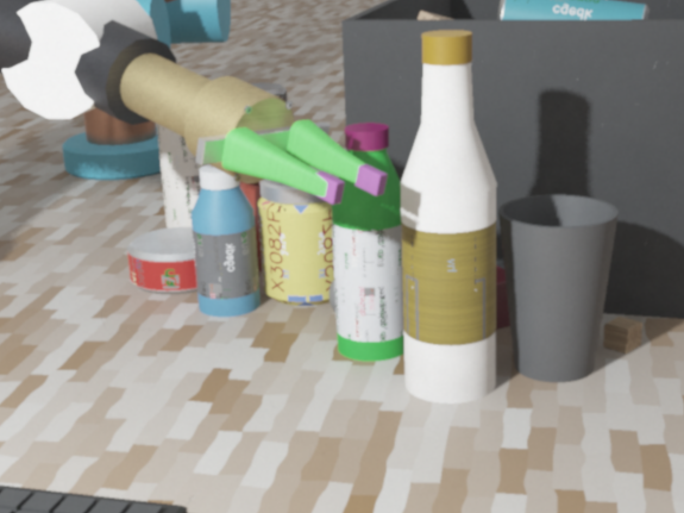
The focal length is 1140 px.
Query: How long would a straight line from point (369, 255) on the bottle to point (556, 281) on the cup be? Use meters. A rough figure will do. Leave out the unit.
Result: 0.13
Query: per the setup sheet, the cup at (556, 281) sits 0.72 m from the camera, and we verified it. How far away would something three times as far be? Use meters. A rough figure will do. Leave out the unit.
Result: 2.16
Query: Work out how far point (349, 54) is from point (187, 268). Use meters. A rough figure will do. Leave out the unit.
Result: 0.22
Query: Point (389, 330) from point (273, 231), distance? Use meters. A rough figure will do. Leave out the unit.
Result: 0.15
